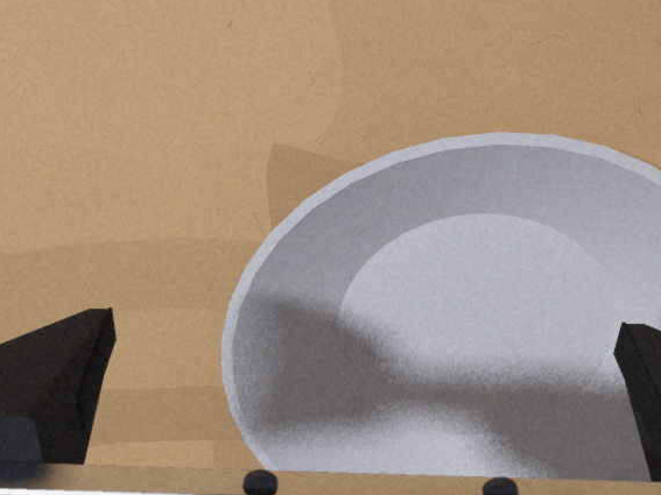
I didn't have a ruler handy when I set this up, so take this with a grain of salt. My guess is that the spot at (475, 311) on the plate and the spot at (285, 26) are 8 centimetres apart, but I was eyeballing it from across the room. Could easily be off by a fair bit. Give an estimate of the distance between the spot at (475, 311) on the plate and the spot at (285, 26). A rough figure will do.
10 centimetres

